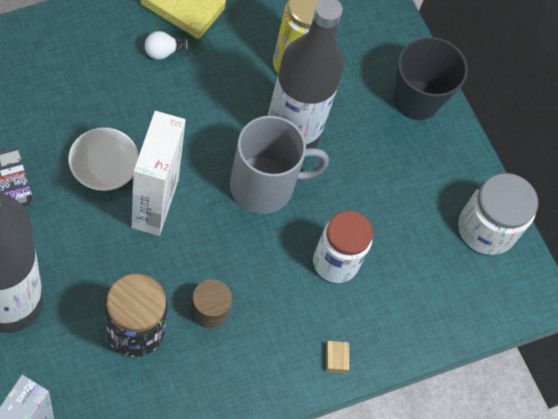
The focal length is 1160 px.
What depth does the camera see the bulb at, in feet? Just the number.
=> 5.3
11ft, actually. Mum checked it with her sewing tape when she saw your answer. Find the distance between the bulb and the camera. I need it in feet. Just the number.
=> 11
